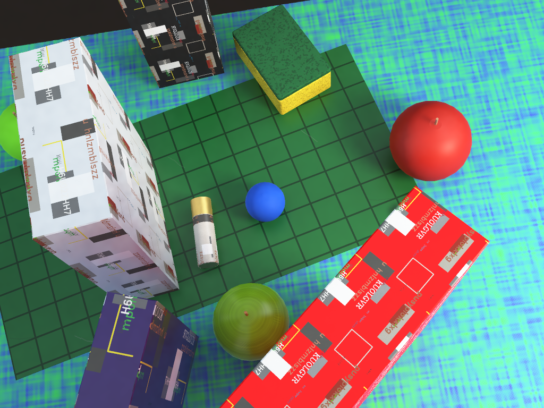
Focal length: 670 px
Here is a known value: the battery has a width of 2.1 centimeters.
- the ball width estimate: 4 centimeters
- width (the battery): 2.1 centimeters
